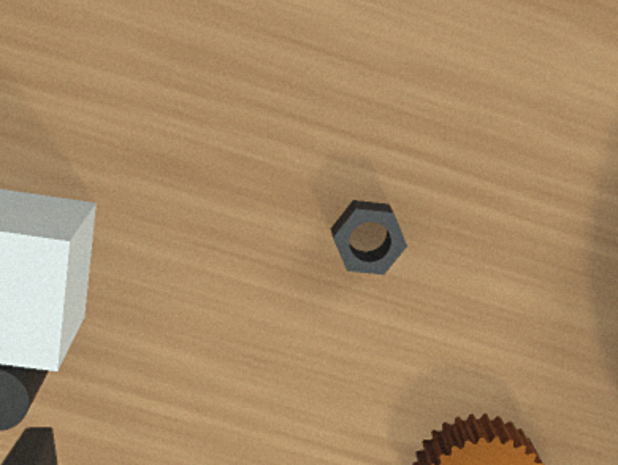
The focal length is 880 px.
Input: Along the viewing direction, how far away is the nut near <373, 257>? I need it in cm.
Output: About 21.8 cm.
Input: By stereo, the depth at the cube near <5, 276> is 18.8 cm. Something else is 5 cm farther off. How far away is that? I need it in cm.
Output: 23.8 cm.
